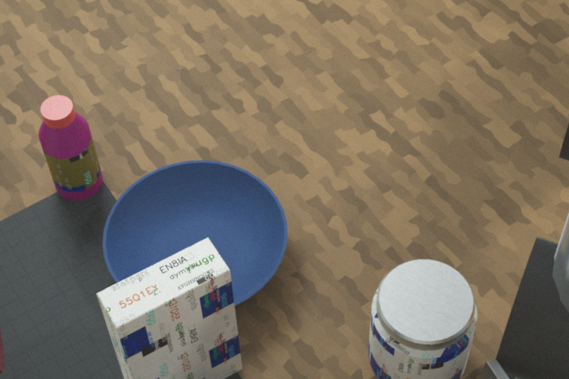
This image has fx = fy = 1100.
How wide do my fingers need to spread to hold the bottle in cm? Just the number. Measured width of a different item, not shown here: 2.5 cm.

4.8

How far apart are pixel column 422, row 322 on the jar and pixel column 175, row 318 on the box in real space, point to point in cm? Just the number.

20.2

